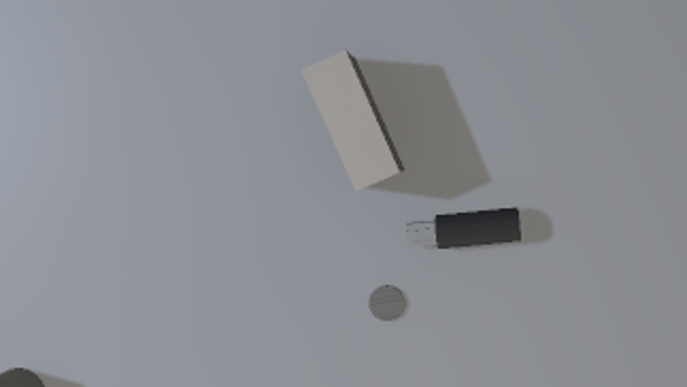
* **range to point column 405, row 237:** 40 cm.
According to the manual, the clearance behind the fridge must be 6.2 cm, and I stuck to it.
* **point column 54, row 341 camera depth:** 43 cm.
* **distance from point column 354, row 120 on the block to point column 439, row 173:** 6 cm.
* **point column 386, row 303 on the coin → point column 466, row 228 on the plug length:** 6 cm.
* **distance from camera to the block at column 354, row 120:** 37 cm.
